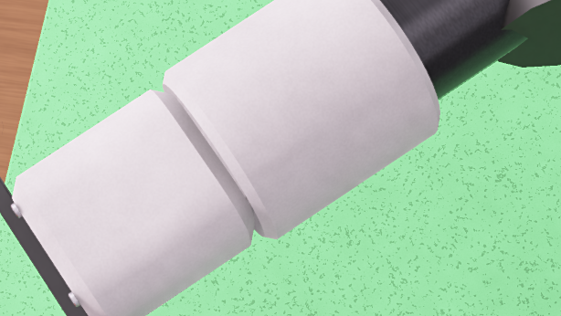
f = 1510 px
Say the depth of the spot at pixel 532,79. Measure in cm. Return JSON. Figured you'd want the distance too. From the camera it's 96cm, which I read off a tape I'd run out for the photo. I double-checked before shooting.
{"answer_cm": 96}
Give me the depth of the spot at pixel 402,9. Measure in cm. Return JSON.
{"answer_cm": 57.9}
